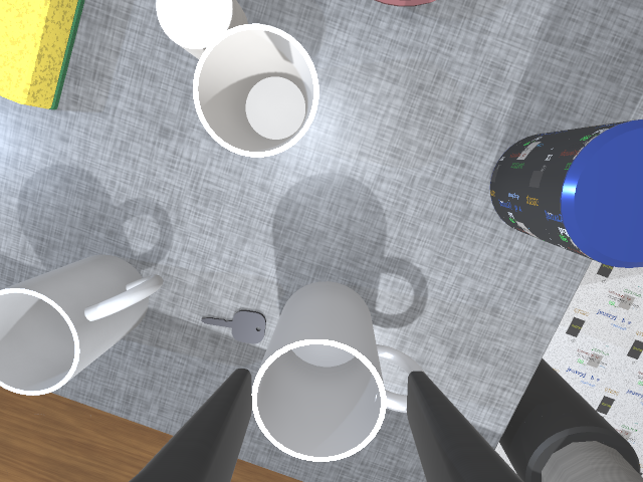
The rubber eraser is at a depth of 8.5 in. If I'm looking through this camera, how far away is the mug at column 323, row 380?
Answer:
12.6 in.
